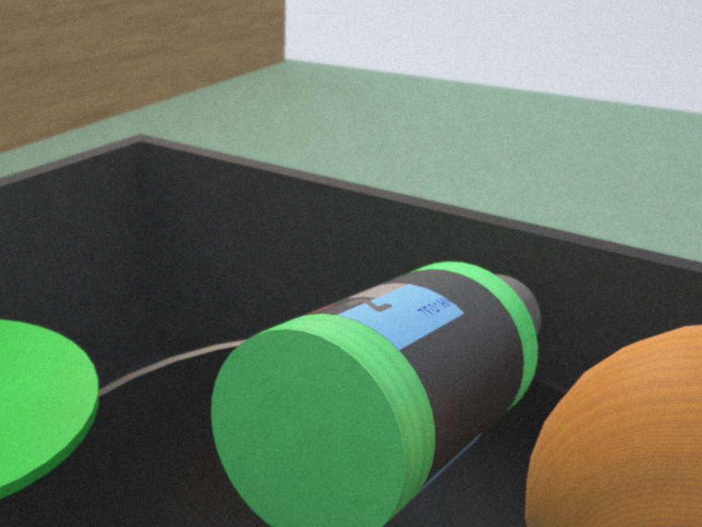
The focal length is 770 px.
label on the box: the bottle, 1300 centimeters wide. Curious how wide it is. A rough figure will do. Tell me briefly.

It looks closer to 5 centimeters, so I'd double-check that 1300 centimeters.

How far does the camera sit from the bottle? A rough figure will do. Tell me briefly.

Approximately 16 centimeters.

